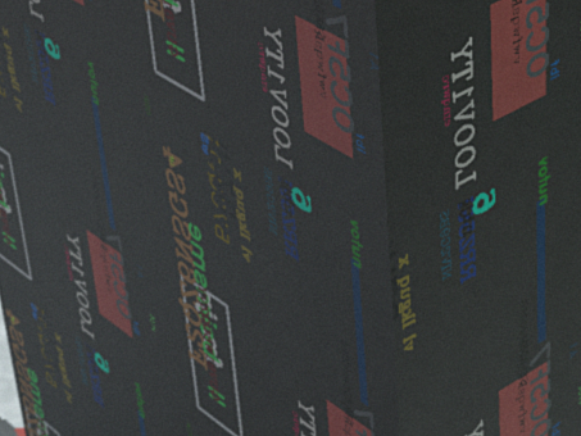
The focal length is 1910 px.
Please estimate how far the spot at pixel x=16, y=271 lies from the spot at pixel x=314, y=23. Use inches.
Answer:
4.1 inches
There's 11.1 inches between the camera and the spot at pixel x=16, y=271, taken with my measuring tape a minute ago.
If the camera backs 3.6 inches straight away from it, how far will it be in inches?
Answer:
14.7 inches
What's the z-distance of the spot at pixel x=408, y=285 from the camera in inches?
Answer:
8 inches
